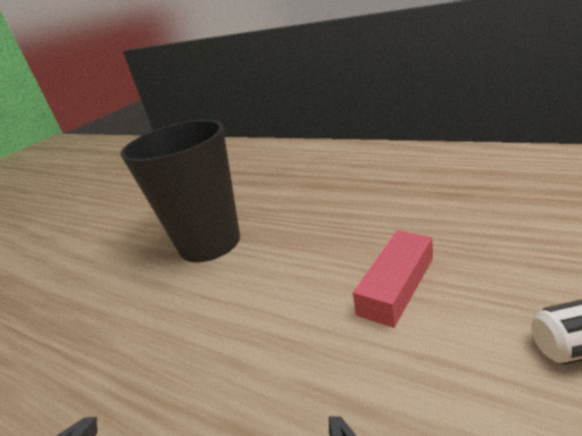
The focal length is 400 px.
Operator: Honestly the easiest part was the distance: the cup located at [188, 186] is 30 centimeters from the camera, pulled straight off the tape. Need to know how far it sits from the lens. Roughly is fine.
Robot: 30 centimeters
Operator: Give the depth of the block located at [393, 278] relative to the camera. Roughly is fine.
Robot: roughly 25 centimeters
